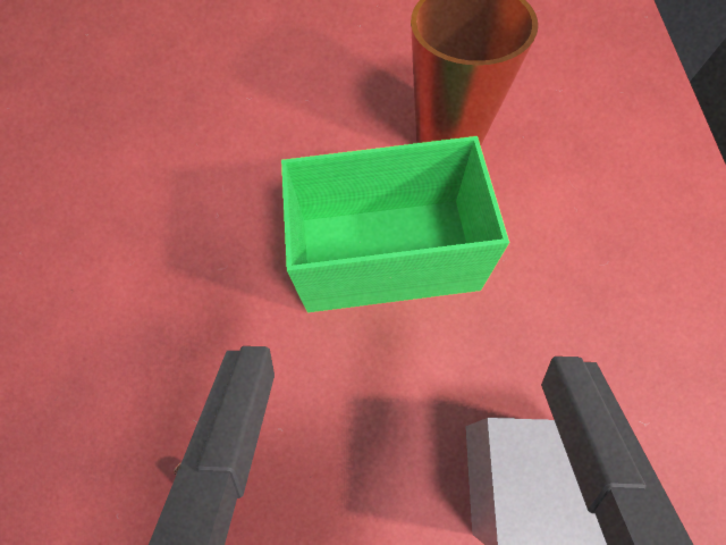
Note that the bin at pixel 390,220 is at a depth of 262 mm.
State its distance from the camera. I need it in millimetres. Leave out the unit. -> 262
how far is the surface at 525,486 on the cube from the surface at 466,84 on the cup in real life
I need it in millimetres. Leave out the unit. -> 185
